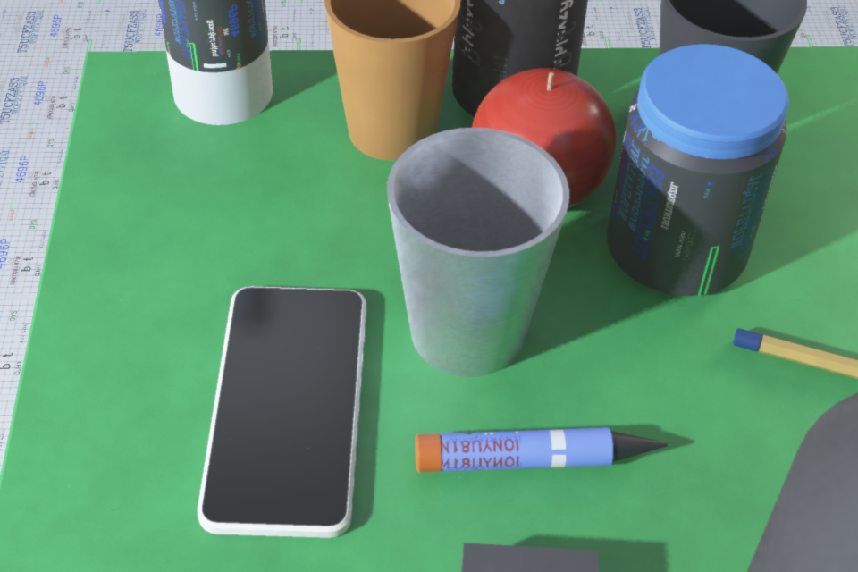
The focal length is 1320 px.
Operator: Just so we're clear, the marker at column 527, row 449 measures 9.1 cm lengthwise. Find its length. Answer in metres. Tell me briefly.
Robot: 0.091 m, as you mentioned.
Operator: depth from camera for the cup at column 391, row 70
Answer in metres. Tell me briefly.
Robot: 0.533 m from the camera.
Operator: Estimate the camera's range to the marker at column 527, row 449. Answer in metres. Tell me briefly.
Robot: 0.467 m.
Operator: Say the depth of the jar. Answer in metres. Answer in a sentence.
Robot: It's 0.476 m away.
